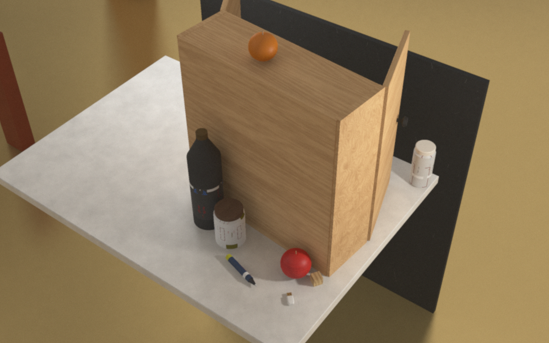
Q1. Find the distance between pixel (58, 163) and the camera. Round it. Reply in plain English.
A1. Approximately 221 cm.

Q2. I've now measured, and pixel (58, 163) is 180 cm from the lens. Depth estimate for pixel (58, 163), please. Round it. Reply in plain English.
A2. It's 180 cm away.

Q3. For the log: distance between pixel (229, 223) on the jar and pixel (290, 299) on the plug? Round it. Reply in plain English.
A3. I get 20 cm.

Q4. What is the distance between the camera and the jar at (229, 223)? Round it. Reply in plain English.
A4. The depth is 154 cm.

